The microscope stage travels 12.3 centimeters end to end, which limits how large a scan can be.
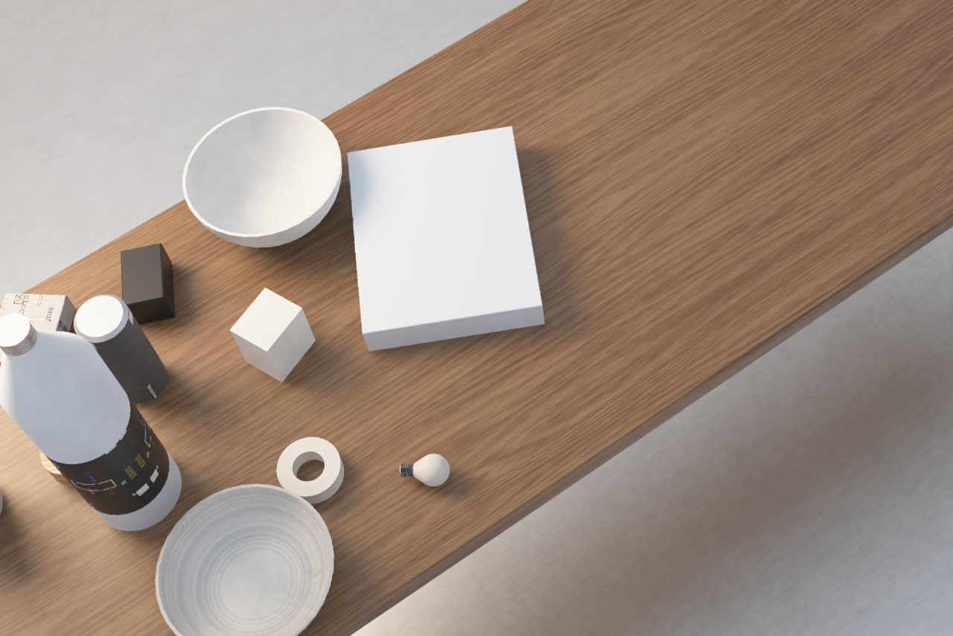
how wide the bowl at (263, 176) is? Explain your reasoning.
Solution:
Distance from the camera ≈ 144.1 cm
Opposite edges: (182, 177), (340, 177)
Size in the image = 340 - 182 = 158 px
Focal length ≈ 1340 px
Real size = distance from the camera · size in the image / focal length = 144.1 · 158 / 1340 = 17.0 cm
